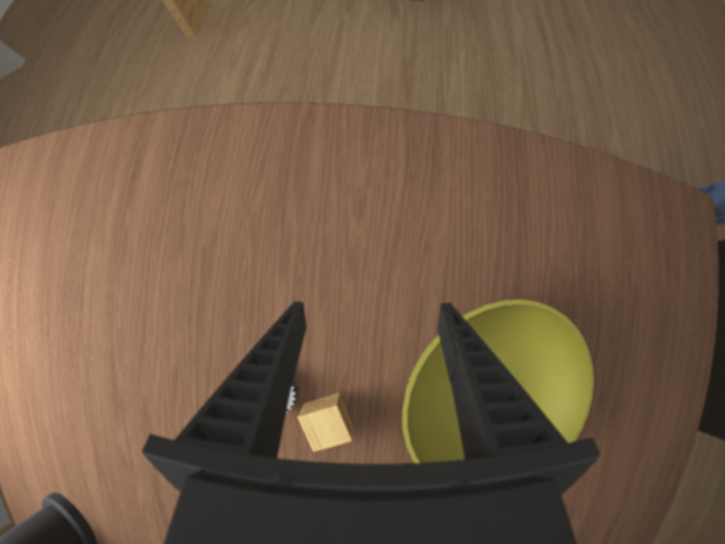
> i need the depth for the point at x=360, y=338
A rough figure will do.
Approx. 23cm
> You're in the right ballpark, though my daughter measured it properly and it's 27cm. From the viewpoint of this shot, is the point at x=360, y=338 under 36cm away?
Yes
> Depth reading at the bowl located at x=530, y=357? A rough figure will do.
Approx. 26cm
